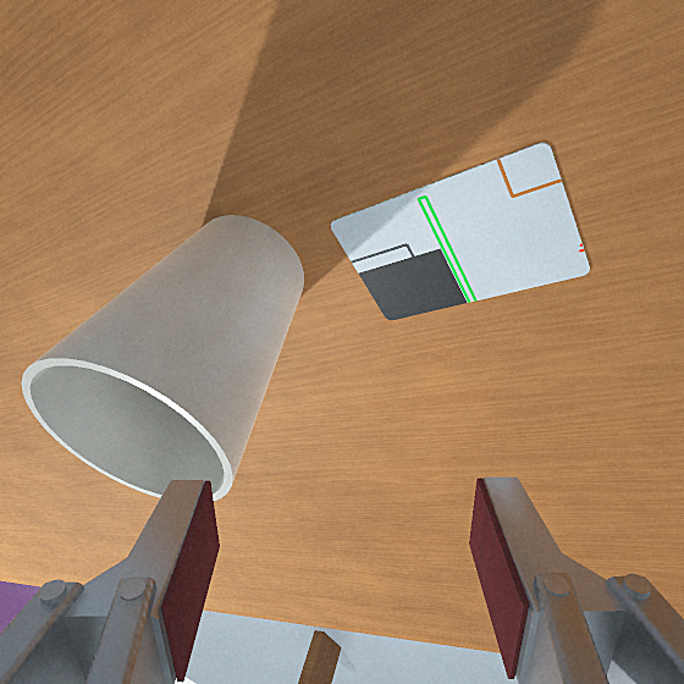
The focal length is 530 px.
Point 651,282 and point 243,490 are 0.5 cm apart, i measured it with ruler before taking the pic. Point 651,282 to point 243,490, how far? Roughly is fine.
I think there's been a mix-up: it looks like 31 cm, not 0.5 cm.
